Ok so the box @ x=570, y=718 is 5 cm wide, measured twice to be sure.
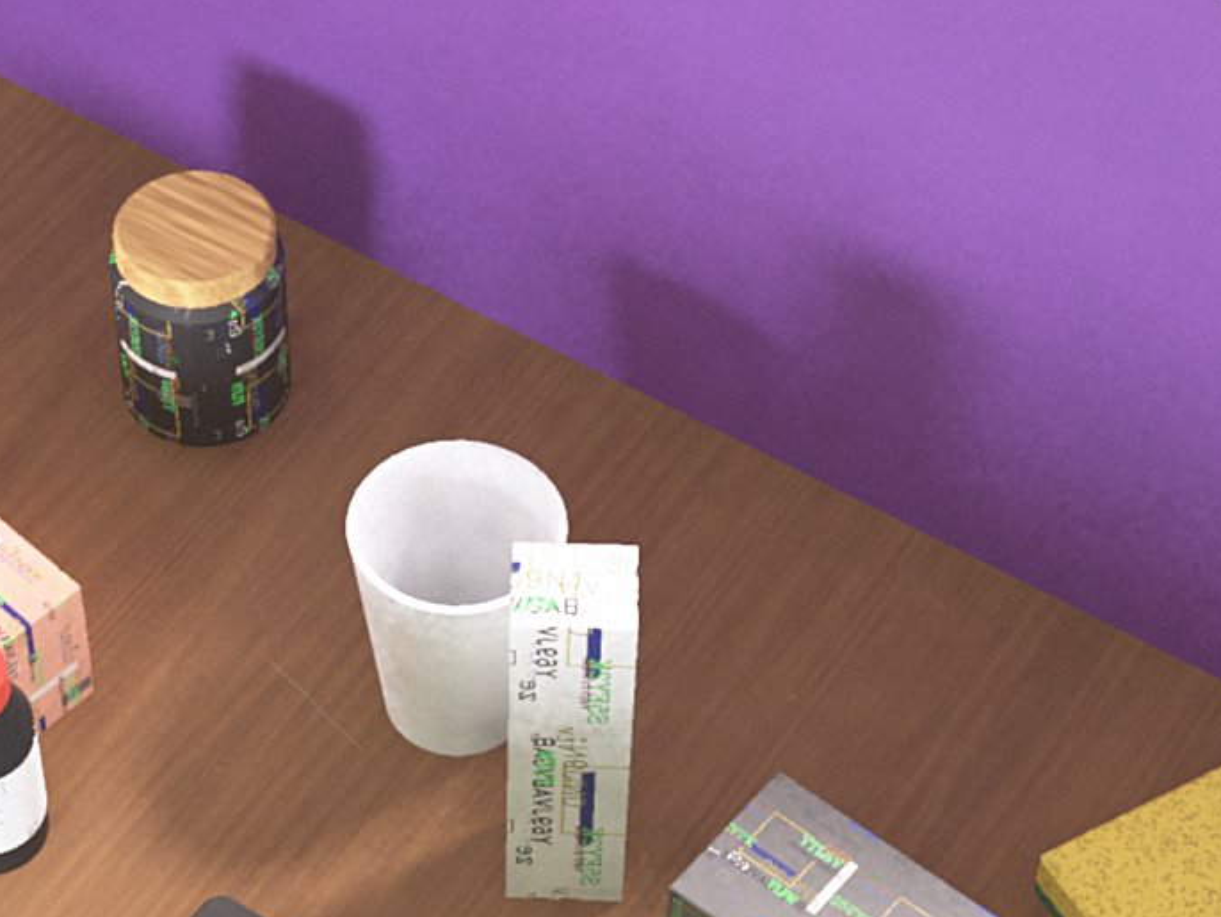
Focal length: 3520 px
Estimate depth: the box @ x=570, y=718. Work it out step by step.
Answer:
True size = 5.0 cm (given)
Edge pixels: (509, 720), (631, 723)
Size in the image = √((631 − 509)² + (723 − 720)²) = 122 px
Depth = focal length × true size ÷ size in the image = 3520 × 5.0 ÷ 122 = 144.3 cm
